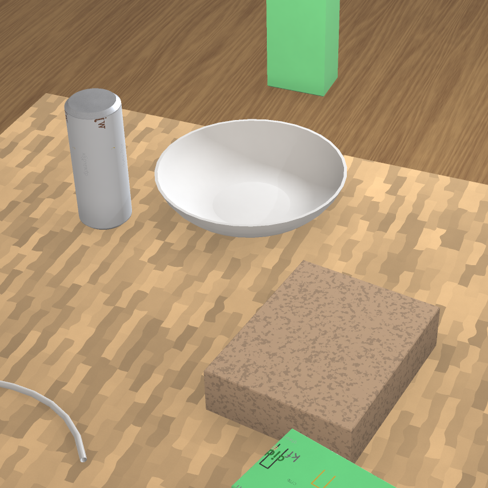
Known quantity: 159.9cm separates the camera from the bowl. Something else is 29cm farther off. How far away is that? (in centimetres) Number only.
188.9
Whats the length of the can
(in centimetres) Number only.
18.6
